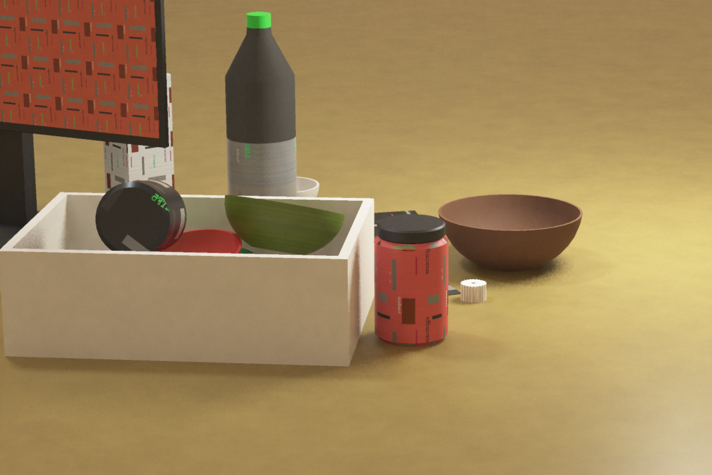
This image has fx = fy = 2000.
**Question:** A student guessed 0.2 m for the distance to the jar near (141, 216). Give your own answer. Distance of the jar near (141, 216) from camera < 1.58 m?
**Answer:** No

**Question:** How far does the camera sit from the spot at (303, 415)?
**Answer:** 2.01 m

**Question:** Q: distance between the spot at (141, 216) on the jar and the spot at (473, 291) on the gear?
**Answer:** 0.42 m

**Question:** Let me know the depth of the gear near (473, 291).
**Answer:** 2.37 m

